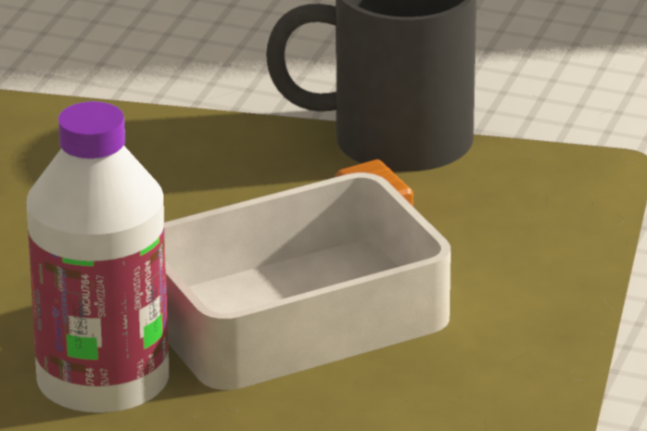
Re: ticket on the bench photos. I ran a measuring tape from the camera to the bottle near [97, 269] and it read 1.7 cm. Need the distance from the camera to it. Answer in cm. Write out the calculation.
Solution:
1.7 cm can't be right, so I'll go by the picture.
Physical size ≈ 6.2 cm
Edges: (30, 260), (164, 254)
Apparent size = √((164 - 30)² + (260 - 254)²) = 134 px
Focal length ≈ 3570 px
Distance = focal length · physical size / apparent size = 3570 · 6.2 / 134 = 165.2 cm
